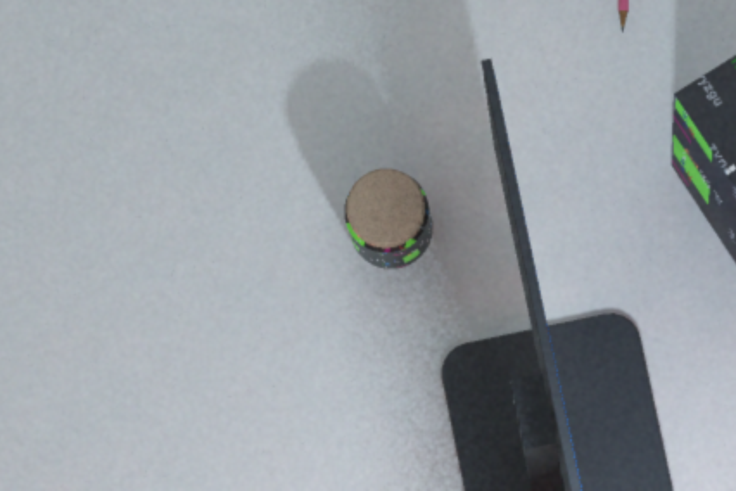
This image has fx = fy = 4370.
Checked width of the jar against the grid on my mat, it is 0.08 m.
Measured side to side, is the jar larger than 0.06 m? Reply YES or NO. YES.
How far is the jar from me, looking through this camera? Around 4.14 m.
